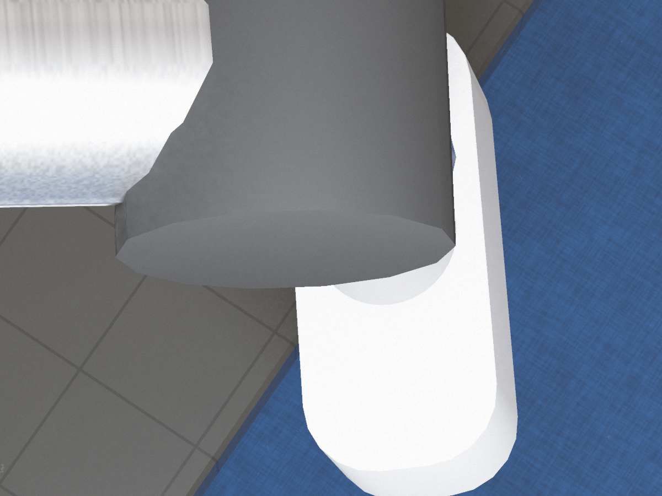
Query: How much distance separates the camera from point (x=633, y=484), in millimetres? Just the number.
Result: 1856
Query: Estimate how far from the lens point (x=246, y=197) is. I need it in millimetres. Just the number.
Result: 699
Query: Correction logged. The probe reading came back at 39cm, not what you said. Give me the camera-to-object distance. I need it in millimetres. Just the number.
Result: 390
